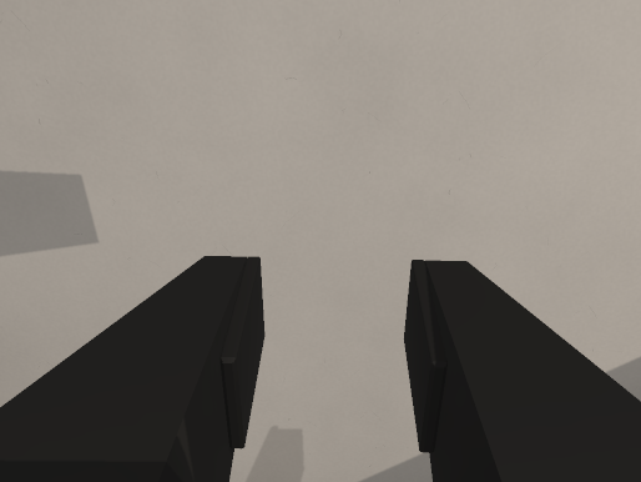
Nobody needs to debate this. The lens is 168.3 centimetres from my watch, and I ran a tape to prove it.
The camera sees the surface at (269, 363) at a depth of 15.1 centimetres.
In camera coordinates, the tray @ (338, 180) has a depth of 12.5 centimetres.
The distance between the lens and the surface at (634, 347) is 14.1 centimetres.
